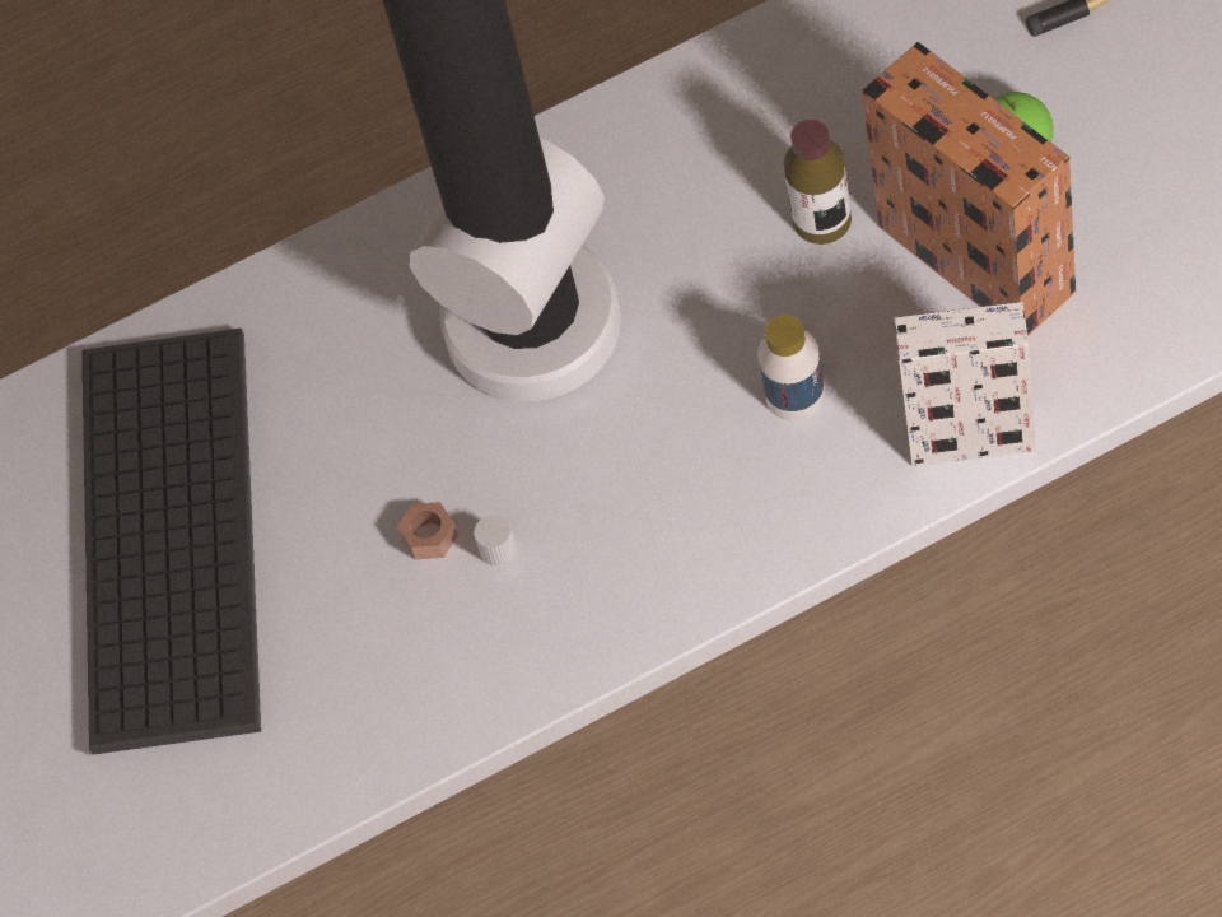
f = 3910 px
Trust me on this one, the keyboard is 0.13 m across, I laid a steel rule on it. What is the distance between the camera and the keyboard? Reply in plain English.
3.03 m.
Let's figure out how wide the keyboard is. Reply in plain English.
It's 0.13 m.
